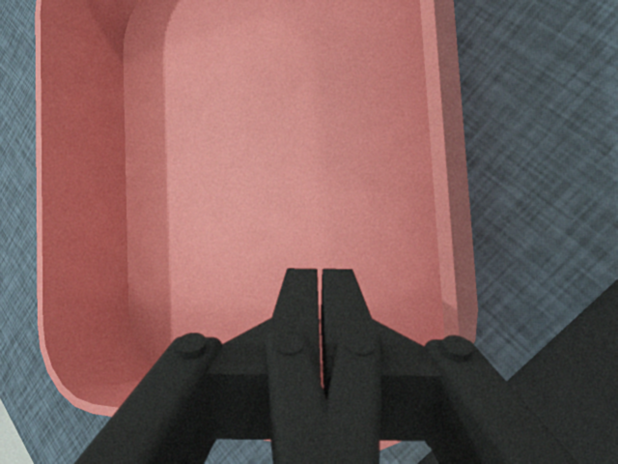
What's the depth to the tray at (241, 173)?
171mm.

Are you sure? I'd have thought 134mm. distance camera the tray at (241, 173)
171mm.

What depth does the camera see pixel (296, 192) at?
160mm.

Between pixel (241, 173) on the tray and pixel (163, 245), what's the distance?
49mm.

